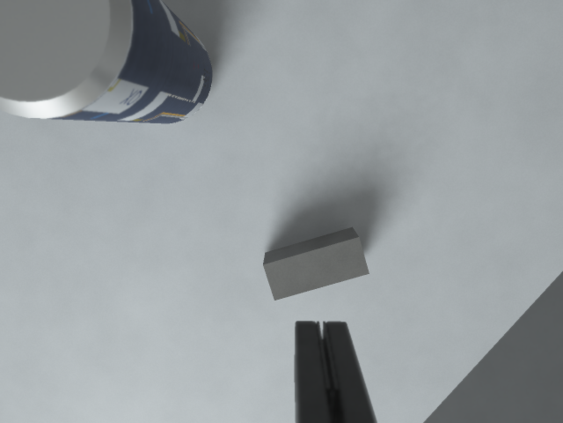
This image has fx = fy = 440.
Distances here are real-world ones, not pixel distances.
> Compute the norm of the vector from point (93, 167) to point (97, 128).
2.3 centimetres
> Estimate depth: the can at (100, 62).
11.2 centimetres
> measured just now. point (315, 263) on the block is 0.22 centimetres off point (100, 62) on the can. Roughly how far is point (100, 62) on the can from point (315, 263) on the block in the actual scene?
0.22 centimetres can't be right. It looks like about 15.4 centimetres.
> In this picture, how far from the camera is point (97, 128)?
24.8 centimetres
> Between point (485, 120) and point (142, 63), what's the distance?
19.2 centimetres
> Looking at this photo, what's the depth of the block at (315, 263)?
23.6 centimetres
